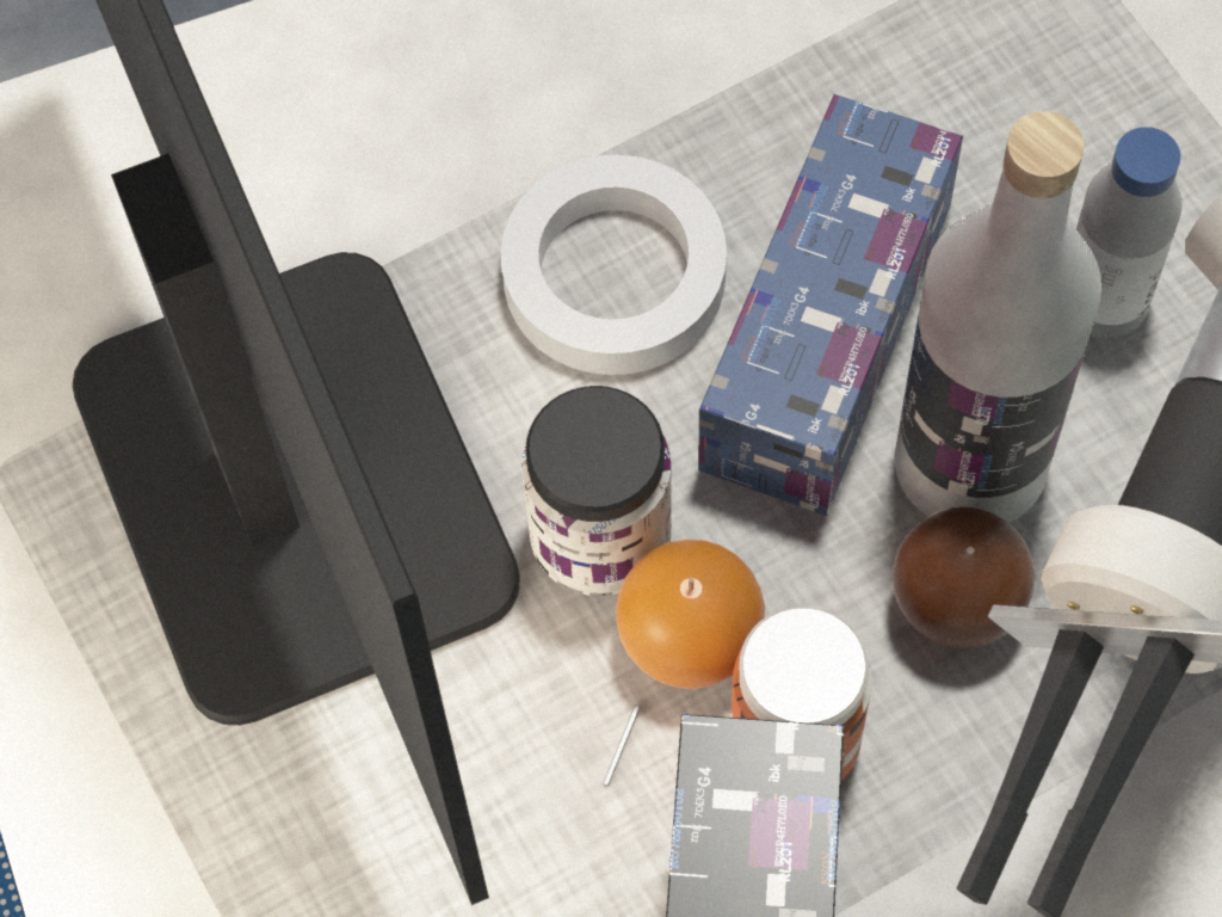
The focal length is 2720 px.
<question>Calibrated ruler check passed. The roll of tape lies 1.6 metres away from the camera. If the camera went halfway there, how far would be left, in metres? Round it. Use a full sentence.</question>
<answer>That would be 0.8 metres.</answer>
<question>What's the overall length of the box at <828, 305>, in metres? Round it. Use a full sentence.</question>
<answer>The span of the box at <828, 305> along its longest direction is 0.23 metres.</answer>
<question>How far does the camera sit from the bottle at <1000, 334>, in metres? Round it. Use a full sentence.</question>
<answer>Measured from the camera, the bottle at <1000, 334> is 1.32 metres away.</answer>
